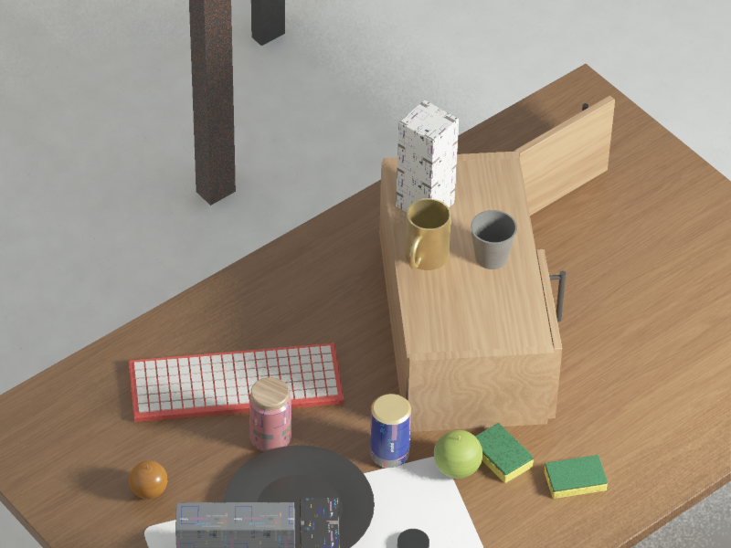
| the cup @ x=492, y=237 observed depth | 4.99 m |
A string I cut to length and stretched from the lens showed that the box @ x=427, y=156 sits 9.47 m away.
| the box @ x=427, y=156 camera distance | 9.47 m |
